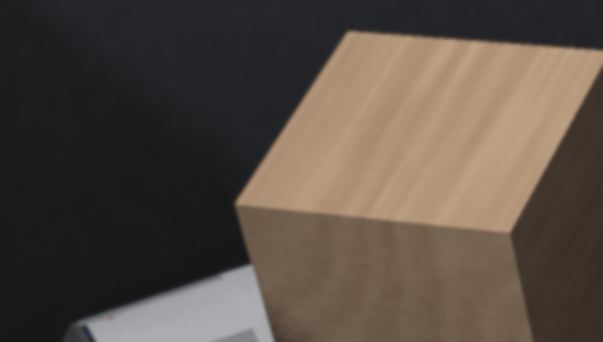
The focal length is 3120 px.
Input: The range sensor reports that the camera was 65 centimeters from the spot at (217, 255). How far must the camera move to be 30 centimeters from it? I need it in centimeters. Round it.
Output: 35 centimeters
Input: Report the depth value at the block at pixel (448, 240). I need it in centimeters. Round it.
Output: 52 centimeters
